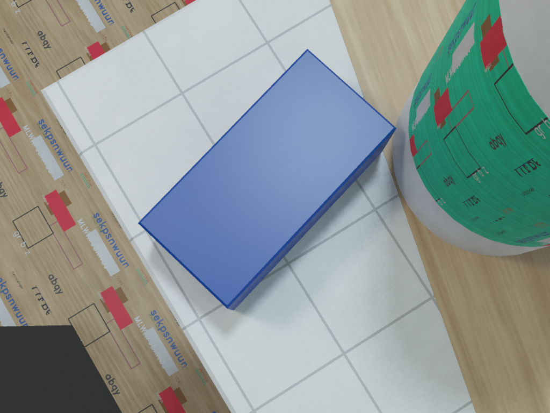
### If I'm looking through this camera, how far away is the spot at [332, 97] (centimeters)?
27.9

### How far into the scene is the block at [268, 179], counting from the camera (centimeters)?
27.4

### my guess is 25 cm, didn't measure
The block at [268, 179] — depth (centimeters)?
27.4

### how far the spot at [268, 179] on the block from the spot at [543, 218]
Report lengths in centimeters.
10

